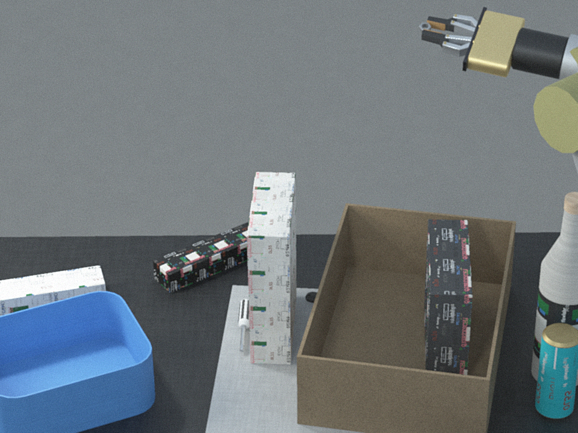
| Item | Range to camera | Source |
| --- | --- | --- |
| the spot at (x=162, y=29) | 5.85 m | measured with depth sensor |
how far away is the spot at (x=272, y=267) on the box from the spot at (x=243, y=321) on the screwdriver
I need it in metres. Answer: 0.2 m.
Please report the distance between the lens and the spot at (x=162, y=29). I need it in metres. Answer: 5.85 m.
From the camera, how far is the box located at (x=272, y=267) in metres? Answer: 2.61 m.
